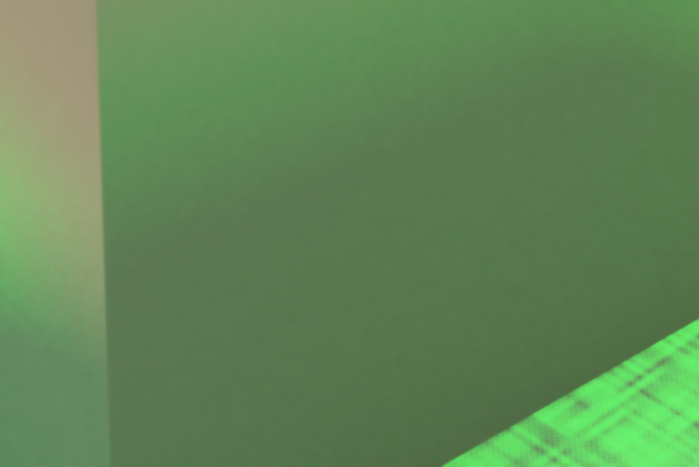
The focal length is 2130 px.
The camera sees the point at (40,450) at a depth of 16.1 in.
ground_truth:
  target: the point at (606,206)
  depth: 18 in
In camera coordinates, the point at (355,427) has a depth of 17.1 in.
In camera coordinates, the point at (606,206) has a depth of 18 in.
